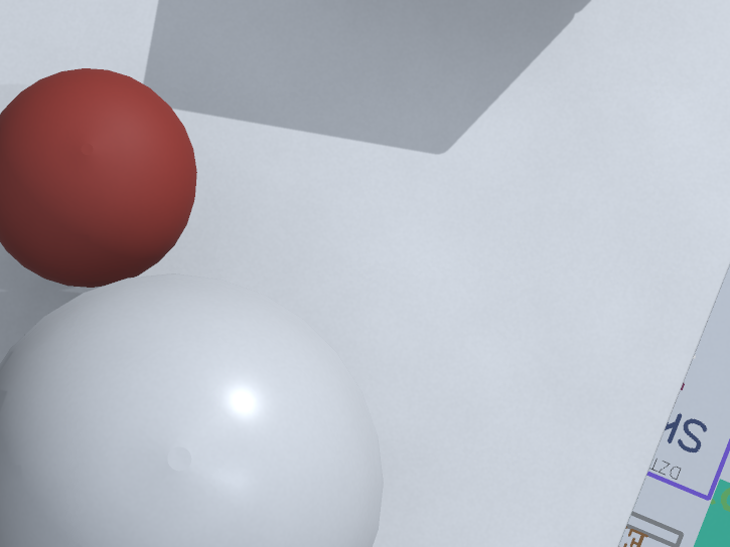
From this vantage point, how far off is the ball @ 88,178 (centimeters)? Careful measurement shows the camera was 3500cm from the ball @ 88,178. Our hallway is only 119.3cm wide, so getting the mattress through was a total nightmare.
About 33.2cm, going by the photo. Is 3500cm a typo?
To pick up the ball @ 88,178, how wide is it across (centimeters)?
around 3.9cm
